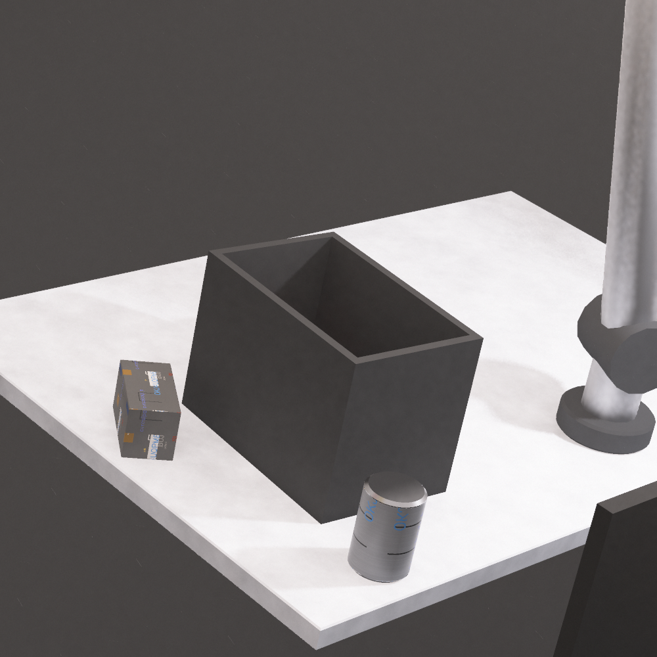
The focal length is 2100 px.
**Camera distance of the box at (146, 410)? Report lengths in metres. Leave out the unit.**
2.54

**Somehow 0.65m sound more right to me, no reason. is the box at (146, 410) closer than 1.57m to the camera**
No

